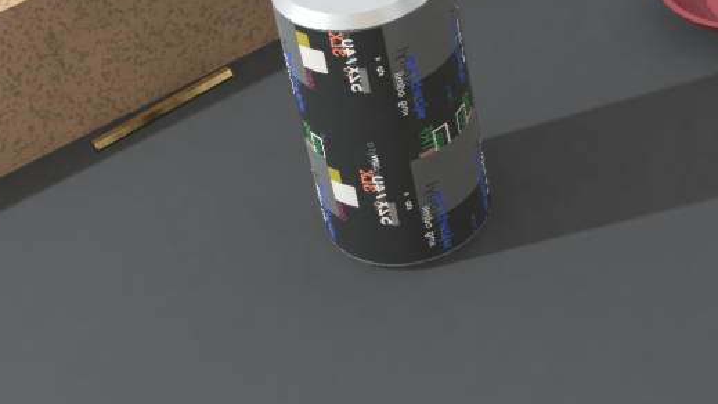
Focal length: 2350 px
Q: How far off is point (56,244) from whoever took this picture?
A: 95.2 centimeters
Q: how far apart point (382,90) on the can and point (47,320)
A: 17.2 centimeters
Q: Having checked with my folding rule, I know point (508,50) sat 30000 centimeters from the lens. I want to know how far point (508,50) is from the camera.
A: Roughly 99.6 centimeters. The 30000 centimeters figure must have the wrong number or unit.
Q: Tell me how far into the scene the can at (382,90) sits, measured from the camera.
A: 84.4 centimeters
